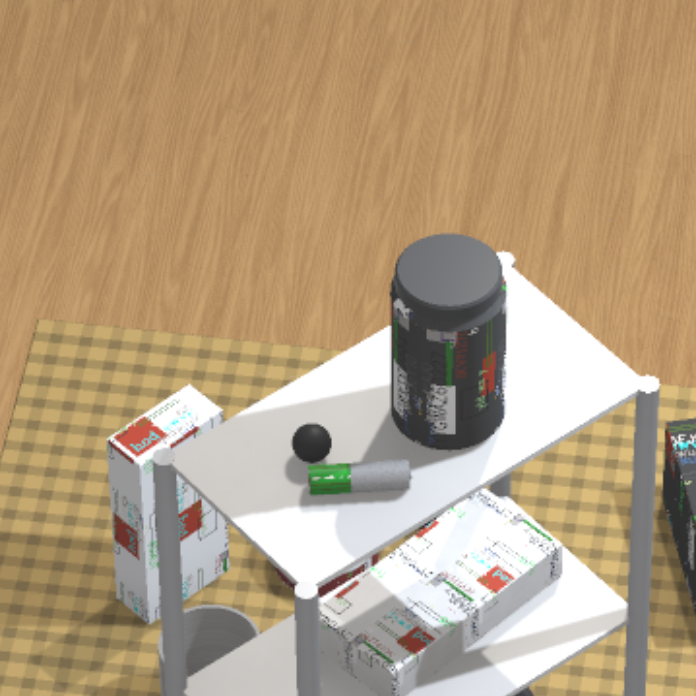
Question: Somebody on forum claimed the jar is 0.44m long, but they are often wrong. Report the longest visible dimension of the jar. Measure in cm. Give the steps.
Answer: Depth ≈ 375.1 cm
Endpoints: (448, 233), (448, 448)
Apparent size = 448 − 233 = 215 px
Focal length ≈ 5420 px
True size = depth × apparent size ÷ focal length = 375.1 × 215 ÷ 5420 = 14.9 cm
